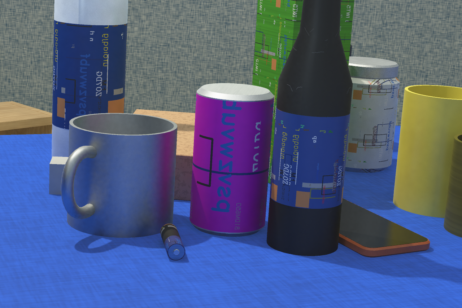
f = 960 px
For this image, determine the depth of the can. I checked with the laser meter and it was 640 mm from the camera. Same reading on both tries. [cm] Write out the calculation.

Distance from the camera = 64.0 cm (given)
There's nothing to calculate: the depth is 64.0 cm.
